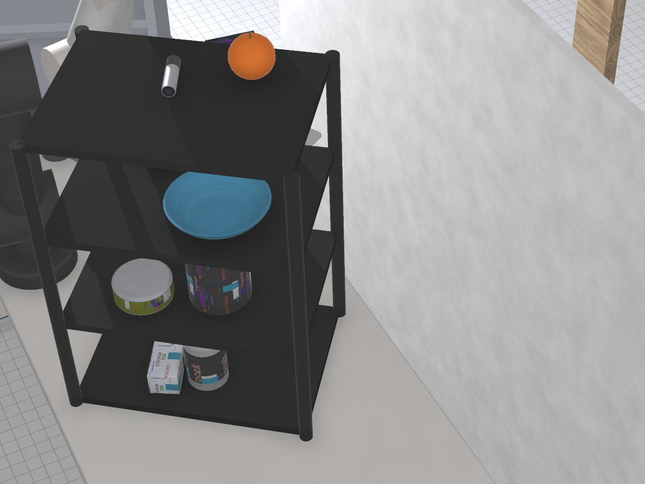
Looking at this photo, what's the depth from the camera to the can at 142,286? 1.92 m
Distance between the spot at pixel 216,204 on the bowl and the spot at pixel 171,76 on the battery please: 0.19 m
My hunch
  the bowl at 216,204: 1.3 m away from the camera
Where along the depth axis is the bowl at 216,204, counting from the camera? 1.85 m
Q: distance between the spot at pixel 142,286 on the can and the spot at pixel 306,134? 0.37 m
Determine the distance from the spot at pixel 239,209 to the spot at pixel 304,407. 0.3 m
